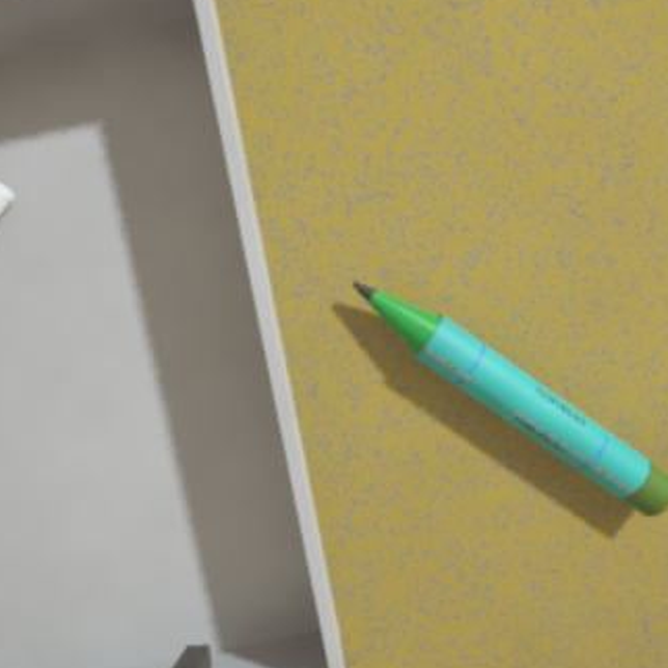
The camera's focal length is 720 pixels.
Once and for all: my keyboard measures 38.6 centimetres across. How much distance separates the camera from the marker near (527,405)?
Looks like 26.5 centimetres.
